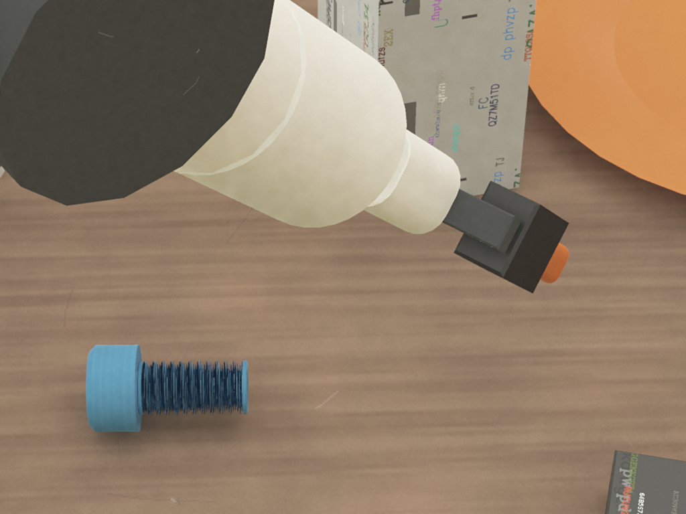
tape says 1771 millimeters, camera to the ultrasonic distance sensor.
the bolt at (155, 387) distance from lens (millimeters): 711
